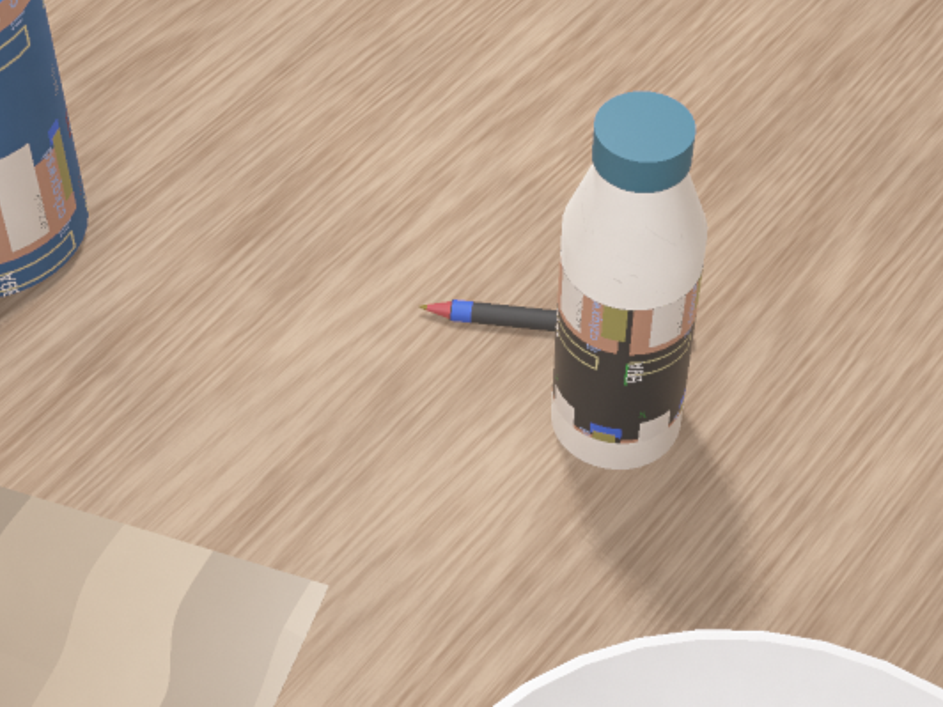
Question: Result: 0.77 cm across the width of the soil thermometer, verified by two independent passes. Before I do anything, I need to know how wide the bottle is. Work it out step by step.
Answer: Depth ≈ 60.3 cm
Endpoints: (558, 275), (698, 284)
Apparent span = √((698 − 558)² + (284 − 275)²) = 140 px
Focal length ≈ 1930 px
True span = depth × apparent span ÷ focal length = 60.3 × 140 ÷ 1930 = 4.4 cm
